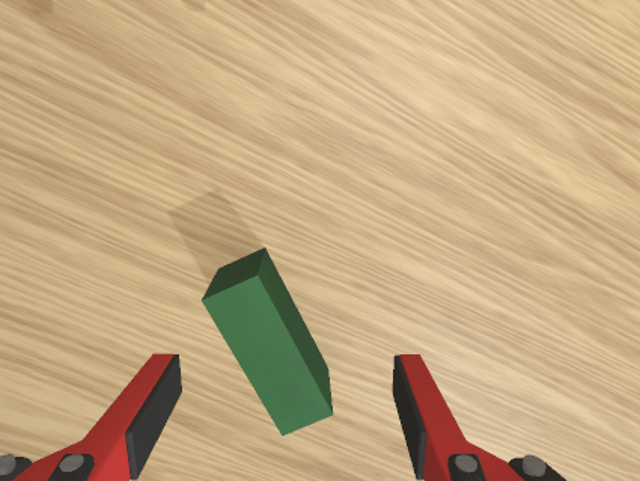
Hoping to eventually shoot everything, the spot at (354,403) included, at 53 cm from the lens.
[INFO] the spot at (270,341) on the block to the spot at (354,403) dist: 12.5 cm.
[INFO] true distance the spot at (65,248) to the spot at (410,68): 27.2 cm.
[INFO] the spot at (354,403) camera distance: 35.5 cm.
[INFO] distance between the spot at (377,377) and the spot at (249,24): 27.8 cm.
